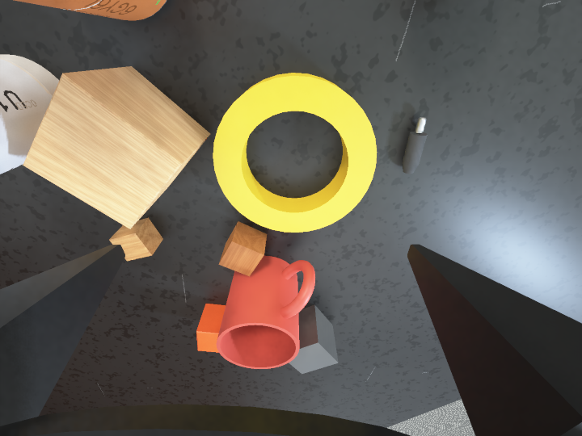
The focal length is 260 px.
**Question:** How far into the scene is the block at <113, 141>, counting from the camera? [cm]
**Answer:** 13.4cm

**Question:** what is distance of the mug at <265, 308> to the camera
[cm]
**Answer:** 20.7cm

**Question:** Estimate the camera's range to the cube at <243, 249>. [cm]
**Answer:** 21.6cm

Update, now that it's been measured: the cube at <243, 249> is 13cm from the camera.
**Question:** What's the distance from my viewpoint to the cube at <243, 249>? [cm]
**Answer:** 13cm

